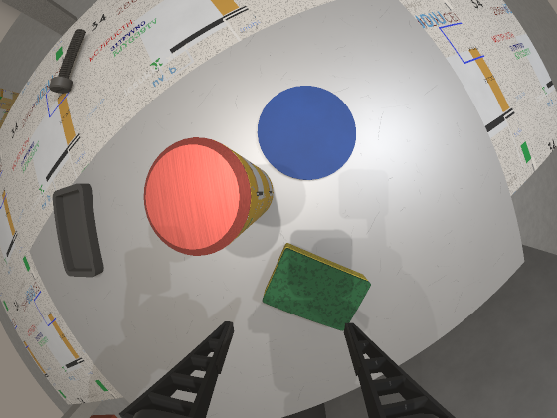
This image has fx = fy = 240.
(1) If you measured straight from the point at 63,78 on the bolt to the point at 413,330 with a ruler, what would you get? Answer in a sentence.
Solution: Going straight from the point at 63,78 on the bolt to the point at 413,330 covers 57.2 cm.
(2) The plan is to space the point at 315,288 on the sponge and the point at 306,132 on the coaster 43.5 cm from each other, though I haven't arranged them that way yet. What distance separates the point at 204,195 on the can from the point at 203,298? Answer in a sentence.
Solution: Between the point at 204,195 on the can and the point at 203,298, the distance is 18.6 cm.
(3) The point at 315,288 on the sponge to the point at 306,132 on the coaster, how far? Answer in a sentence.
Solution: The distance from the point at 315,288 on the sponge to the point at 306,132 on the coaster is 14.4 cm.
